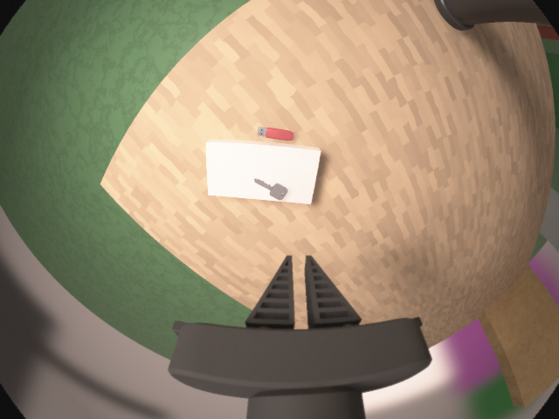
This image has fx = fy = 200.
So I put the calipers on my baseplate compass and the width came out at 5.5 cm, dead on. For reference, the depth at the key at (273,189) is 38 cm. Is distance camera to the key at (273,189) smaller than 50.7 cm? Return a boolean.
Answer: True
